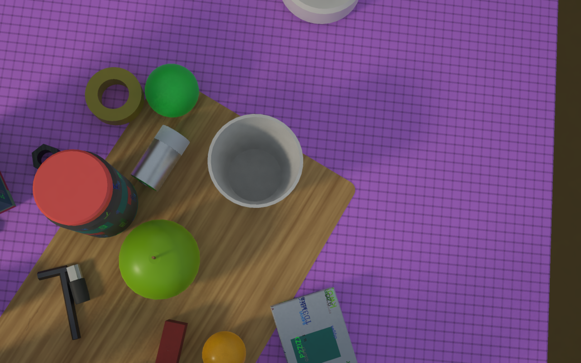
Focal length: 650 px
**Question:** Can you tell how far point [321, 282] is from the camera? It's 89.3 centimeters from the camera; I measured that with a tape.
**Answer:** 89.3 centimeters

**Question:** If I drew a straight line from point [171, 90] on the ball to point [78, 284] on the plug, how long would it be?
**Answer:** 28.2 centimeters

